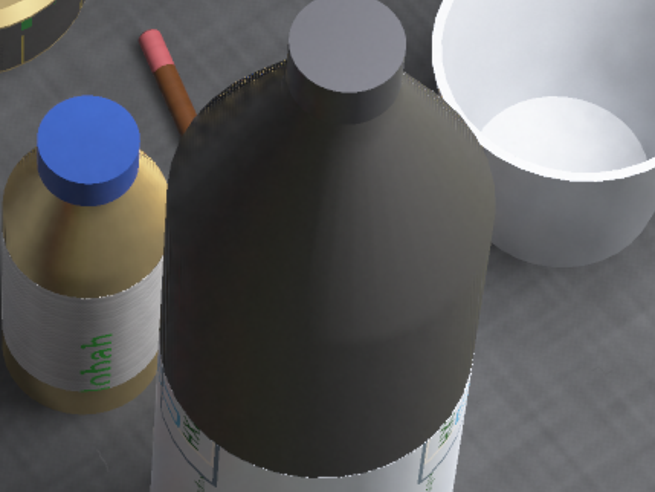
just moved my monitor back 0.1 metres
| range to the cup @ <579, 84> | 1.8 metres |
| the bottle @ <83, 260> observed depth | 1.7 metres |
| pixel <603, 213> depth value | 1.7 metres |
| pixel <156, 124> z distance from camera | 1.8 metres |
